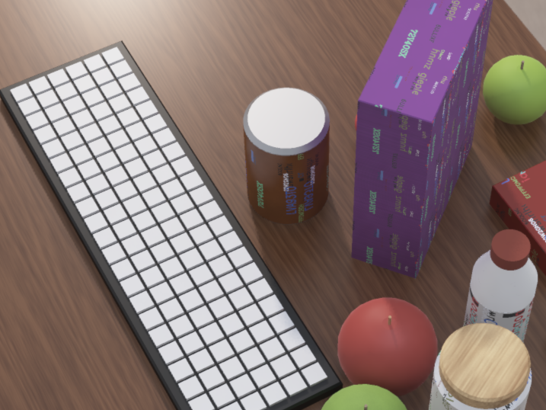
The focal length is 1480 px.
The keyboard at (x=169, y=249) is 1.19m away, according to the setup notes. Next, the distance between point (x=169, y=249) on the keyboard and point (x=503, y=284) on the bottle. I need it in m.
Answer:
0.282
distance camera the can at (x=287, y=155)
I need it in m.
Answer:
1.141
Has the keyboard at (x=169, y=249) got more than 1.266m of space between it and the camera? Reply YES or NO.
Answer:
NO
